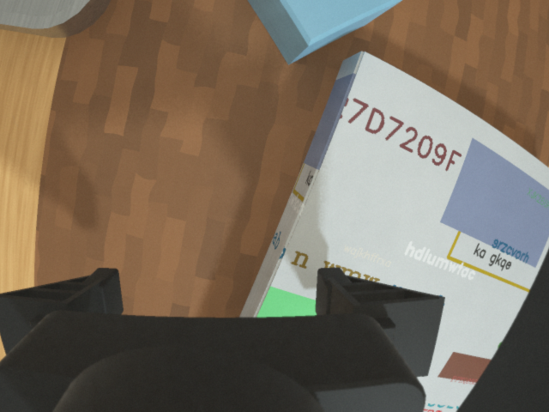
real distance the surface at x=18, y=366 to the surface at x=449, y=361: 7.6 inches.
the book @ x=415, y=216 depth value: 5.9 inches.
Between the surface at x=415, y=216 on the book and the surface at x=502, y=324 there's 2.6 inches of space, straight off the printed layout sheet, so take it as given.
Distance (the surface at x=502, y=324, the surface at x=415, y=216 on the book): 2.6 inches.
